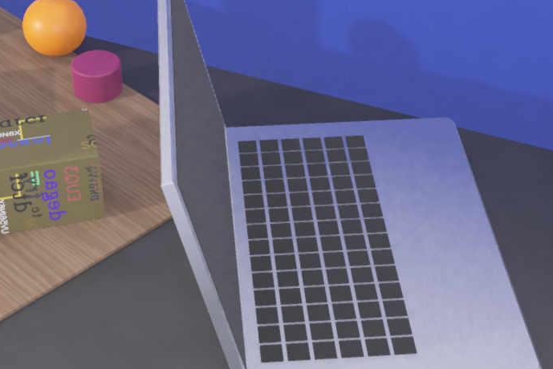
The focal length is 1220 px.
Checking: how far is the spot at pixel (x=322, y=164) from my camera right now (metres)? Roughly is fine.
1.04 m
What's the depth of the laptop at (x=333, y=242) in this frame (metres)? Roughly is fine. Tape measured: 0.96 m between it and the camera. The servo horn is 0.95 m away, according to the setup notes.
0.96 m
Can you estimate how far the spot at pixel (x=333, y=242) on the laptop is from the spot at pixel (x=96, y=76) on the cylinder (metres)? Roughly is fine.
0.29 m
